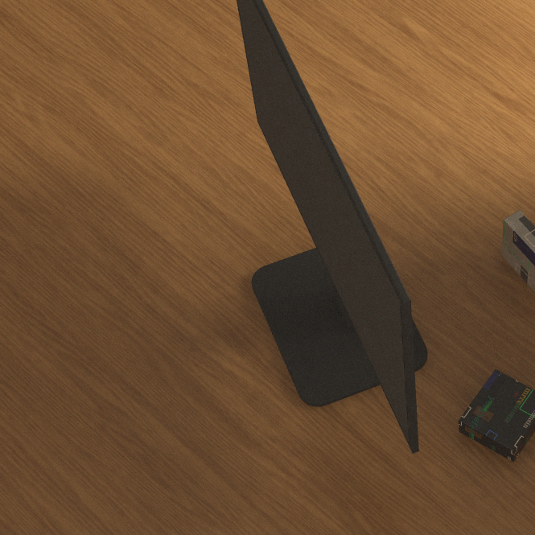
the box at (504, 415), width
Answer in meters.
0.08 metres
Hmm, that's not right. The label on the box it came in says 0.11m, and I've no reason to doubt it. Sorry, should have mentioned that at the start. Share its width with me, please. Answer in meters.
0.11 metres
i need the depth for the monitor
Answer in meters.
2.43 metres
